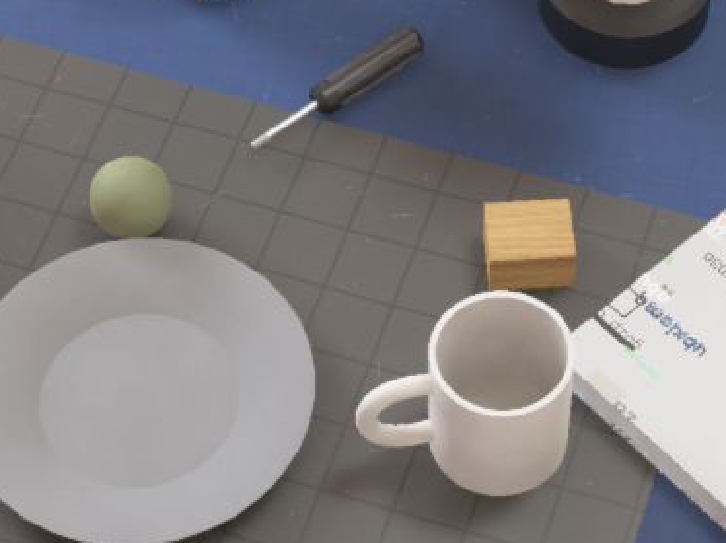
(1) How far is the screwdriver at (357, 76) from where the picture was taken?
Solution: about 1.36 metres
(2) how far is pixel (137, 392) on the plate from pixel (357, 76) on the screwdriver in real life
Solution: about 0.21 metres
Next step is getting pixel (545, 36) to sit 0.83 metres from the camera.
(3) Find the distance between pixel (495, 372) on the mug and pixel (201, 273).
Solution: about 0.16 metres
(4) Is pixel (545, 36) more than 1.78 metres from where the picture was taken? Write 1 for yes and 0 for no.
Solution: 0
